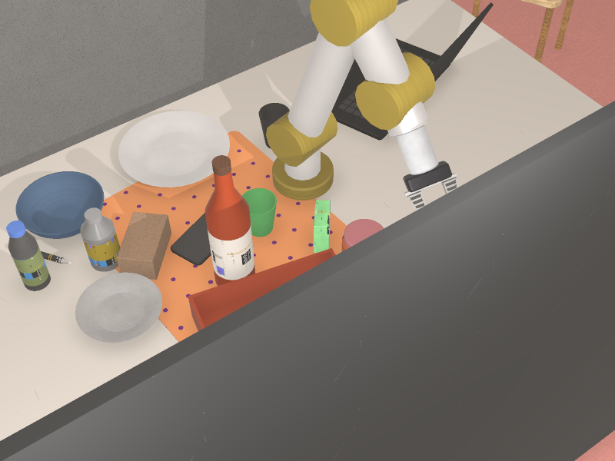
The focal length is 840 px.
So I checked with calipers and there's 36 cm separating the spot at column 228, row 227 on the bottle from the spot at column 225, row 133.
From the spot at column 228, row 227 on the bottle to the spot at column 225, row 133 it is 36 cm.
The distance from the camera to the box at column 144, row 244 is 125.8 cm.
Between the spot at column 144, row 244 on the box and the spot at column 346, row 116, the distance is 45.4 cm.
